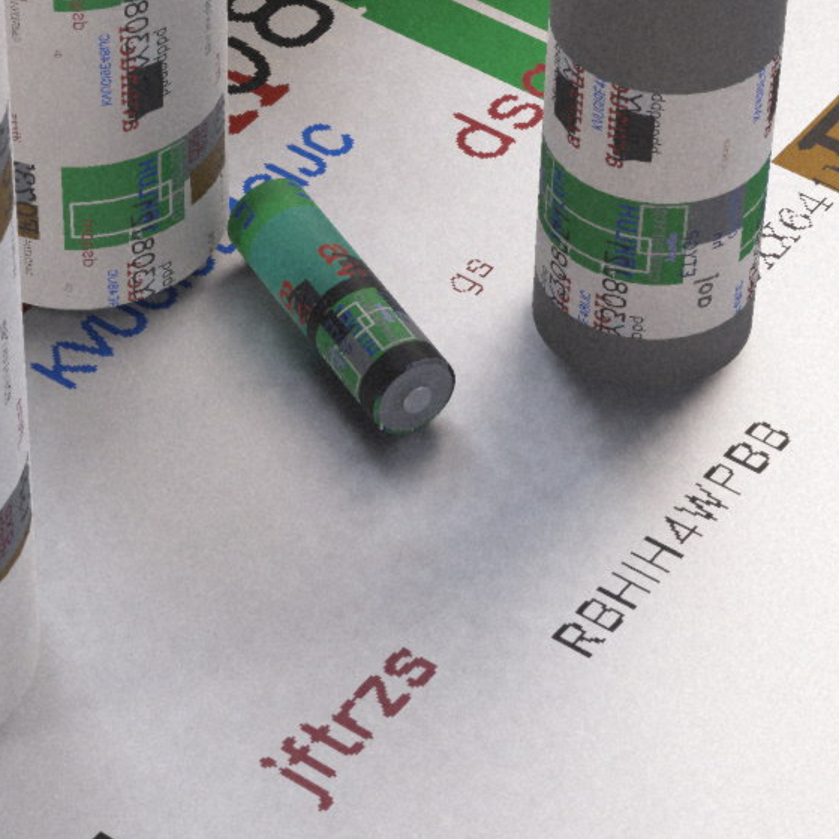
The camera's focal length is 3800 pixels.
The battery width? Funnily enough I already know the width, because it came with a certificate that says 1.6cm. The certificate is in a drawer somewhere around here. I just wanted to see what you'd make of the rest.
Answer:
1.6cm, as you mentioned.
